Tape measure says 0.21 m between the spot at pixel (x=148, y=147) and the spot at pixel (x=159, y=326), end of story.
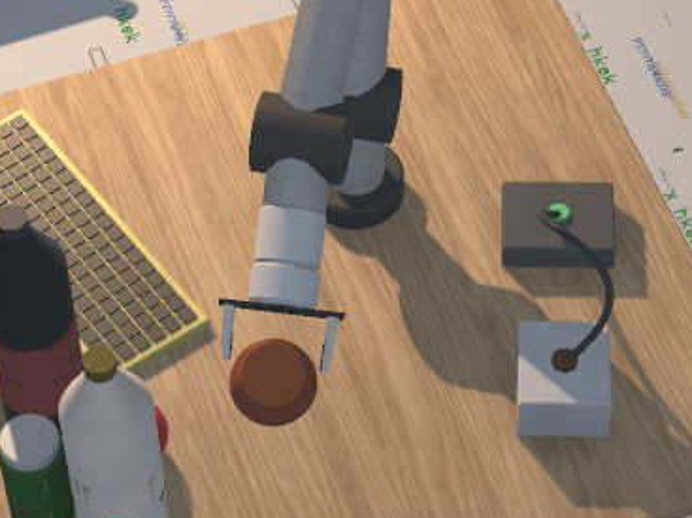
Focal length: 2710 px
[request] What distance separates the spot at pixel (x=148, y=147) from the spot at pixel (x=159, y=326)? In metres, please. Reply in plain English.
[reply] Measured in 3D, the distance from the spot at pixel (x=148, y=147) to the spot at pixel (x=159, y=326) is 0.21 m.
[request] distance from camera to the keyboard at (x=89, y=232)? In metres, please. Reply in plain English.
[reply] The camera is separated from the keyboard at (x=89, y=232) by 2.38 m.
